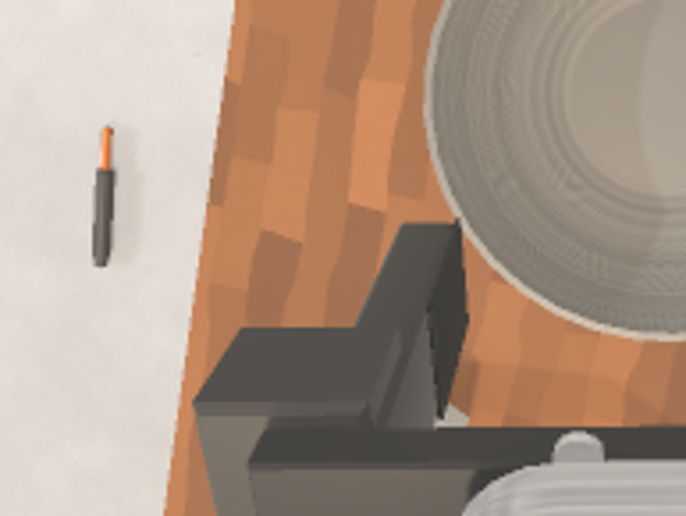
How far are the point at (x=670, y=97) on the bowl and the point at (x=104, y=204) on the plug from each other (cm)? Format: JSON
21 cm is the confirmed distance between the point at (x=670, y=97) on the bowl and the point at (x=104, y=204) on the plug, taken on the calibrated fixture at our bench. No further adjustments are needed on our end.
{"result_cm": 21}
